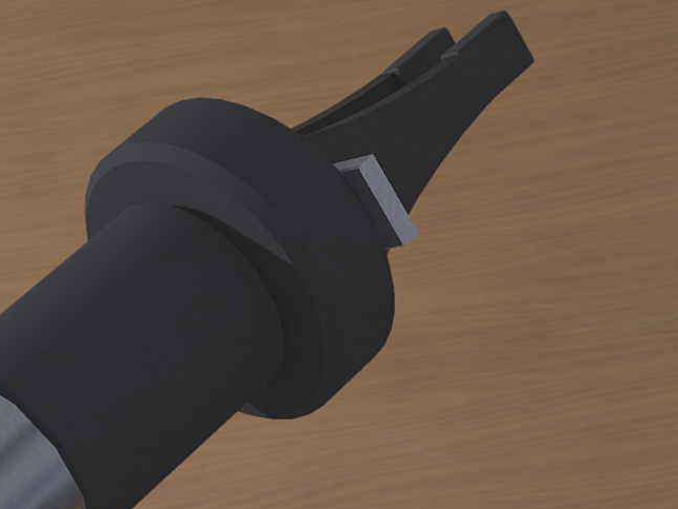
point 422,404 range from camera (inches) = 65.8
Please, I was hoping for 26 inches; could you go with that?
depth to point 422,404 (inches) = 65.8
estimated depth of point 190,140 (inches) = 28.2
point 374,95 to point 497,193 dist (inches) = 36.3
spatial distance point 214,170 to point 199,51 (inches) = 42.4
